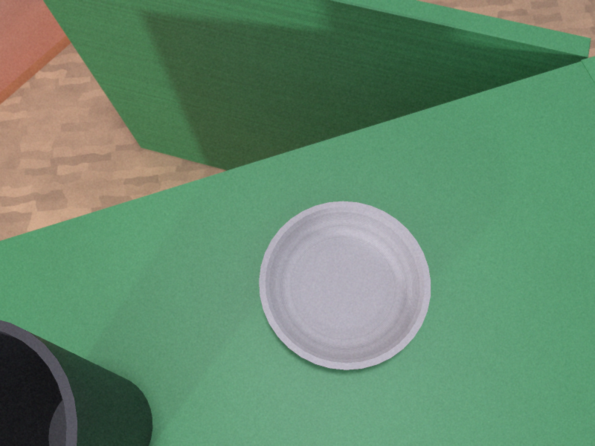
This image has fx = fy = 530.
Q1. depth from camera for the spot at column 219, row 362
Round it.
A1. Roughly 0.26 m from the viewpoint.

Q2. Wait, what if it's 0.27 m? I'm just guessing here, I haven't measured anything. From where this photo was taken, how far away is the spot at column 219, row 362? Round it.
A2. 0.26 m from the camera.

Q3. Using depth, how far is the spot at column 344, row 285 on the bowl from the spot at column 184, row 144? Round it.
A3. 0.4 m

